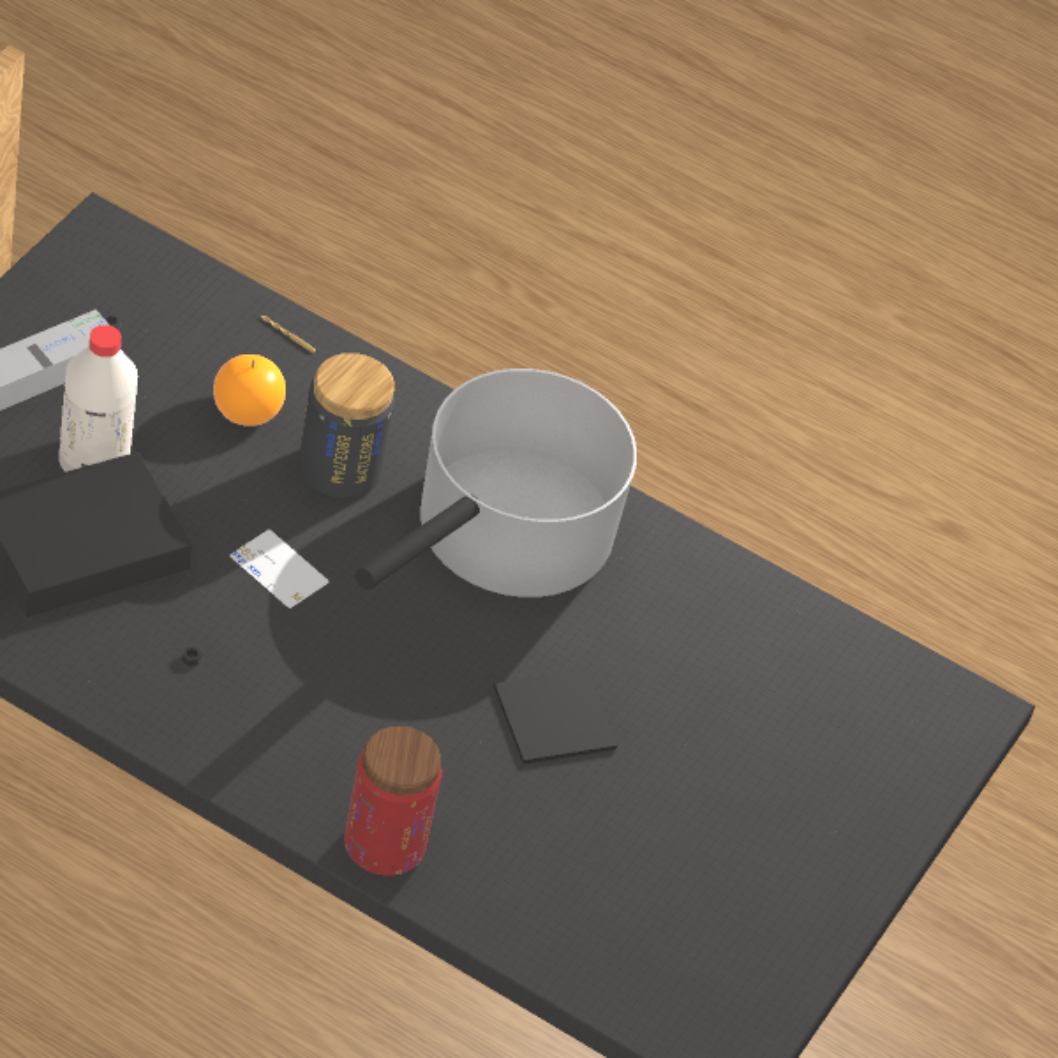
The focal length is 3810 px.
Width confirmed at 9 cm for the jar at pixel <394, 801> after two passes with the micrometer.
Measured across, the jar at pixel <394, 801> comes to 9 cm.
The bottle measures 8 cm across.
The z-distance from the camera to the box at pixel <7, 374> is 468 cm.
